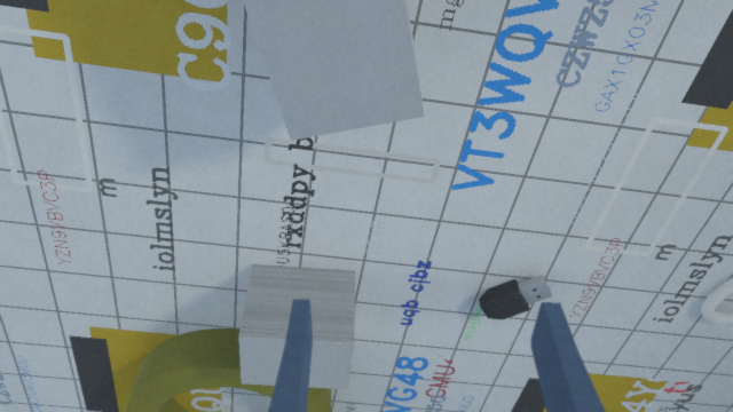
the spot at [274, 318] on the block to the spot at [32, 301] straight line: 13 centimeters
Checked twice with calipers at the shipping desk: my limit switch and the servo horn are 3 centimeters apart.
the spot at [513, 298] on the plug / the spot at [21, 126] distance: 22 centimeters
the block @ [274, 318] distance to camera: 26 centimeters
